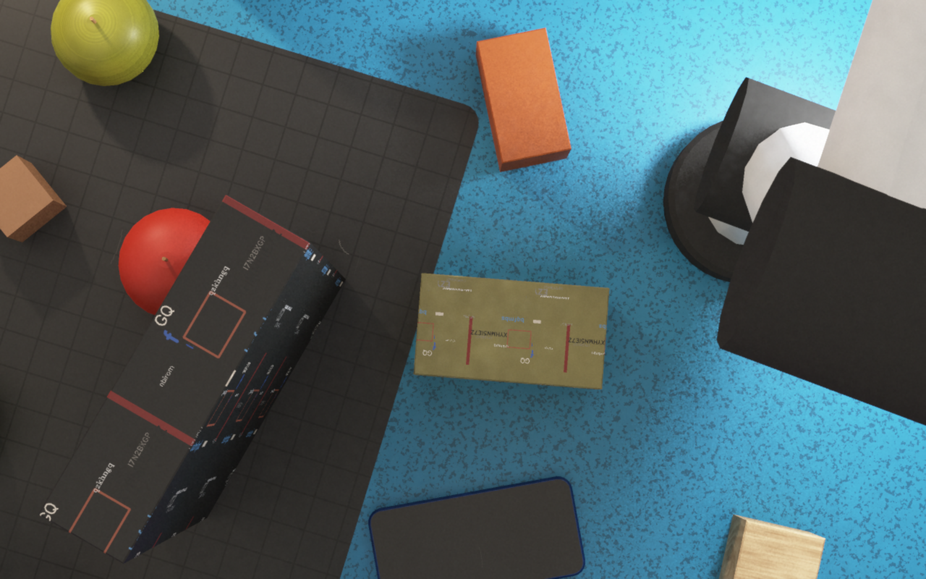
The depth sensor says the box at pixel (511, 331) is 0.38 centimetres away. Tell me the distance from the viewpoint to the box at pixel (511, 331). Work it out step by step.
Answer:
0.38 centimetres can't be right, so I'll go by the picture.
Physical size ≈ 12.5 cm
Opposite edges: (417, 324), (604, 338)
Size in the image = √((604 - 417)² + (338 - 324)²) = 188 px
Focal length ≈ 1640 px
Depth = focal length × physical size / size in the image = 1640 × 12.5 / 188 = 109.0 cm
